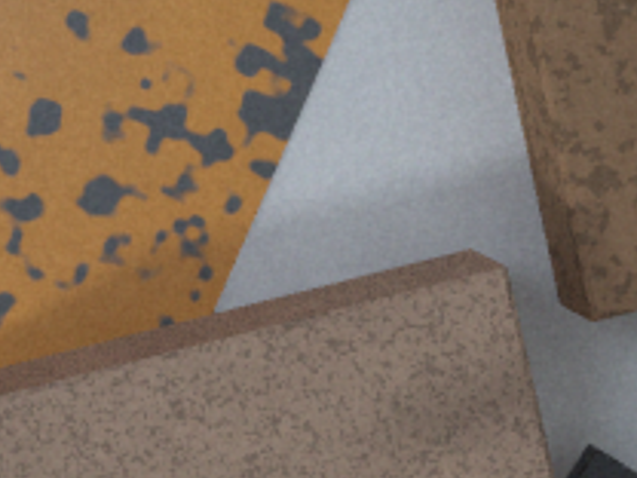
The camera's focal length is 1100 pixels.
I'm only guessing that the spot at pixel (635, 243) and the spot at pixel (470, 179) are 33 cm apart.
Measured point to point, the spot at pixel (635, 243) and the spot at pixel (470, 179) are 3 cm apart.
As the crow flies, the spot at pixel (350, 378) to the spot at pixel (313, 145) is 4 cm.
